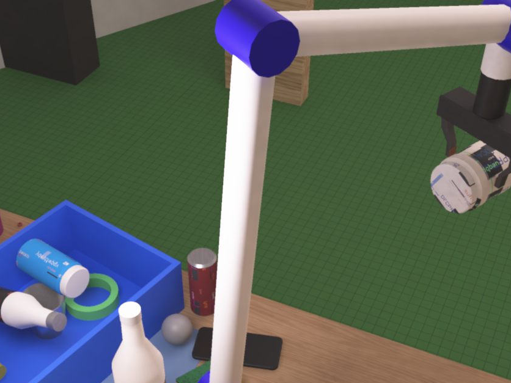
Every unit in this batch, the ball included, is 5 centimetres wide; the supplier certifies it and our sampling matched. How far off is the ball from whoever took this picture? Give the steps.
Actual size ~ 5.0 cm (given)
Opposite edges: (161, 329), (192, 329)
Size in the image = 192 - 161 = 31 px
Focal length ~ 780 px
Depth = focal length * actual size / size in the image = 780 * 5.0 / 31 = 125.8 cm
